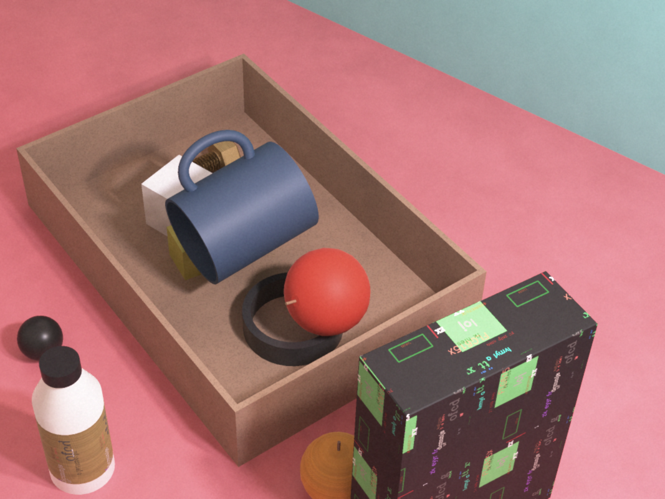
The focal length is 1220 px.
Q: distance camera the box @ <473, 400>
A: 808mm
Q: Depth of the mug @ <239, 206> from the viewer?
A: 1045mm
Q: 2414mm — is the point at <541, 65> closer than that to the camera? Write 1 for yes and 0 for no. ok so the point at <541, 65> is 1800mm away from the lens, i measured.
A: 1
